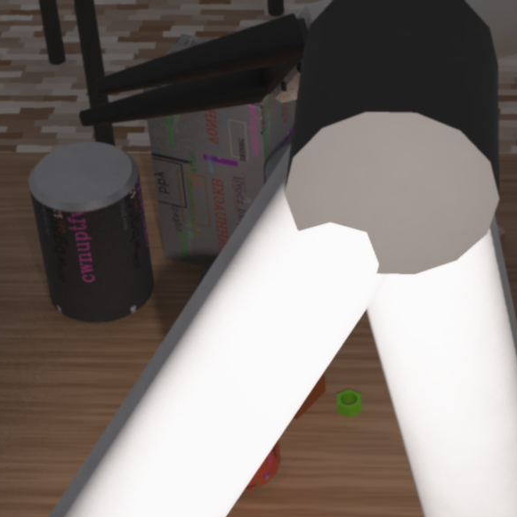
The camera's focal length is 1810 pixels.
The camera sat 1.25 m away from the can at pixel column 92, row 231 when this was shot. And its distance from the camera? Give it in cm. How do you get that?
Distance from the camera ~ 125.0 cm (from the question)
No estimate is needed, so the answer is 125.0 cm.
